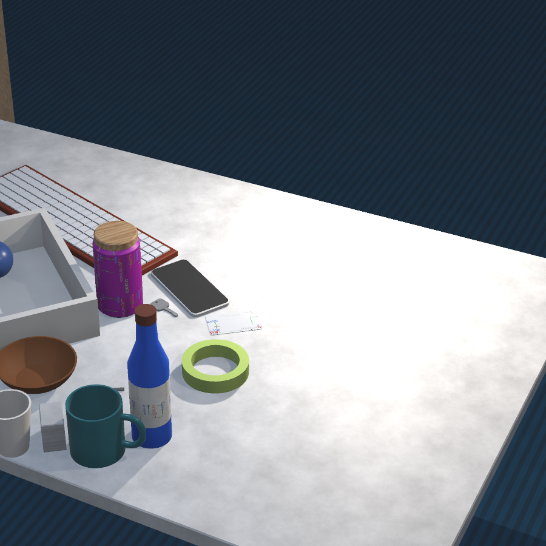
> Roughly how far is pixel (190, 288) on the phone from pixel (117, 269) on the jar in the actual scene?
0.17m
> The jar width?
Maybe 0.08m.
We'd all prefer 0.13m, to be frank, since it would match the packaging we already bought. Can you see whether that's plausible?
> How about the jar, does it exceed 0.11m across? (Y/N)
N
